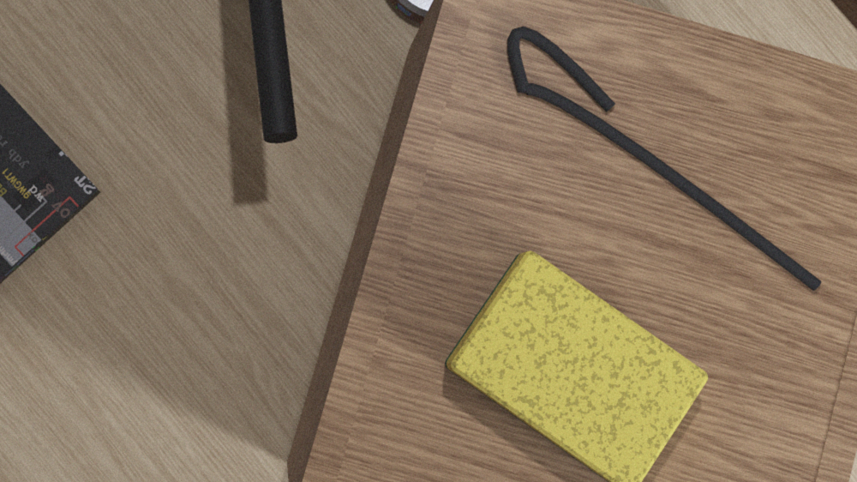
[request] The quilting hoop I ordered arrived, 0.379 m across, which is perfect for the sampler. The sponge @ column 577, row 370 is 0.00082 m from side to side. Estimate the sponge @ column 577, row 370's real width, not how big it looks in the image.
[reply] Roughly 0.074 m. The 0.00082 m figure must have the wrong number or unit.
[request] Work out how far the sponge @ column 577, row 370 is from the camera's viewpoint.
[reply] 0.717 m
